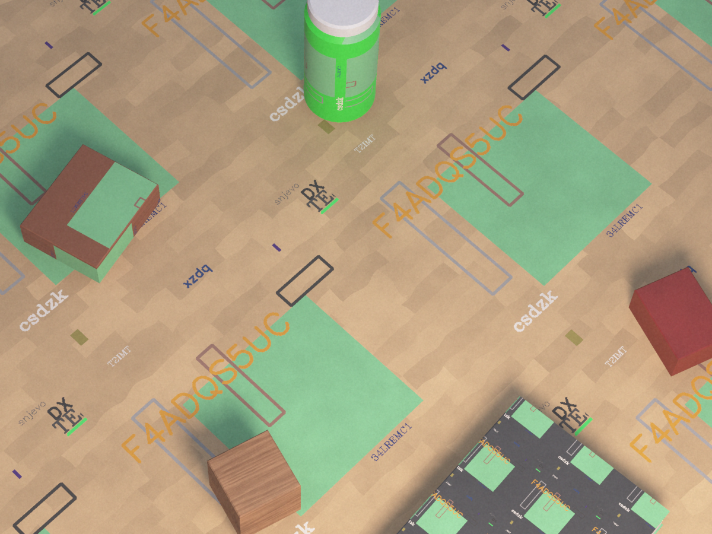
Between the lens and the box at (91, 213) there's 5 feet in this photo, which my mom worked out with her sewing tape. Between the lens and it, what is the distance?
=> 5 feet.
